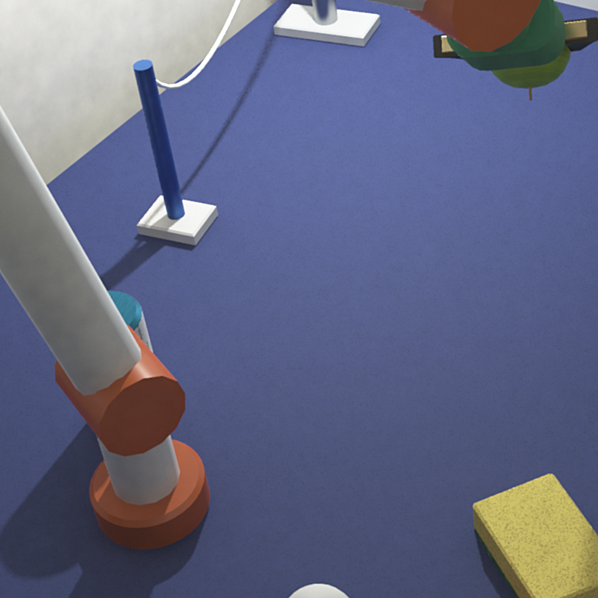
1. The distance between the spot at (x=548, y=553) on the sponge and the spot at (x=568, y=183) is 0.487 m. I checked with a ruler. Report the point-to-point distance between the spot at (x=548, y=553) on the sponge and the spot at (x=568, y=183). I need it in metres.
The vector from the spot at (x=548, y=553) on the sponge to the spot at (x=568, y=183) has a length of 0.487 m.
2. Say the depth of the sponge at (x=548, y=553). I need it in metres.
The distance between the lens and the sponge at (x=548, y=553) is 0.984 m.
